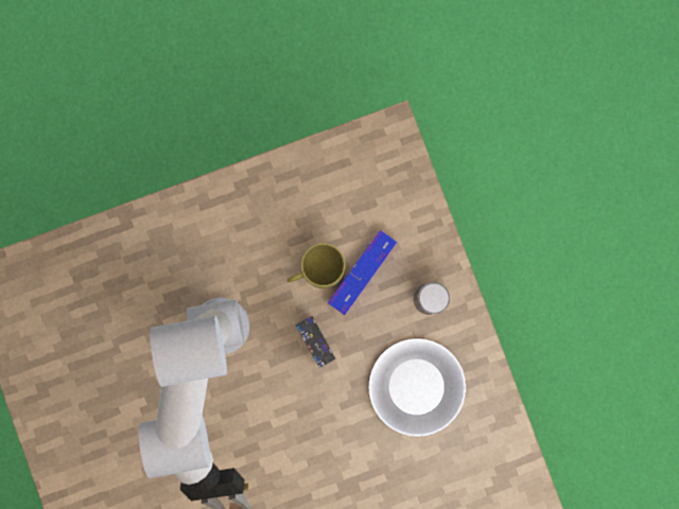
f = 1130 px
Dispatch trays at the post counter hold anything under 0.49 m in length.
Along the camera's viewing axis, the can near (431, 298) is 2.33 m out.
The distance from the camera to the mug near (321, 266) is 2.45 m.
